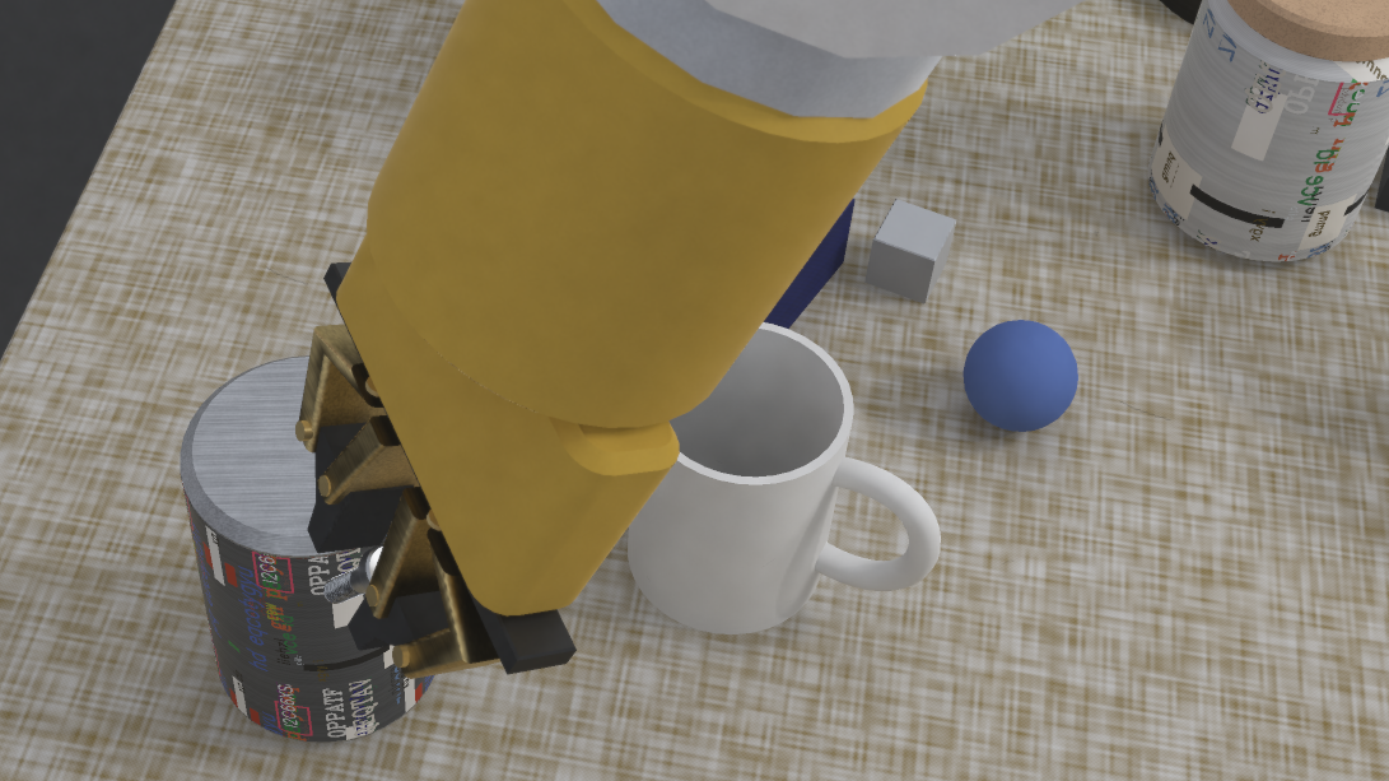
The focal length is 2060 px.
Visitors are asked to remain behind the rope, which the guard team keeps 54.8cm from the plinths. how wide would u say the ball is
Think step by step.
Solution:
Distance ≈ 72.1 cm
Edges: (980, 336), (1059, 415)
Apparent size = √((1059 − 980)² + (415 − 336)²) = 112 px
True size = distance × apparent size ÷ focal length = 72.1 × 112 ÷ 2060 = 3.9 cm
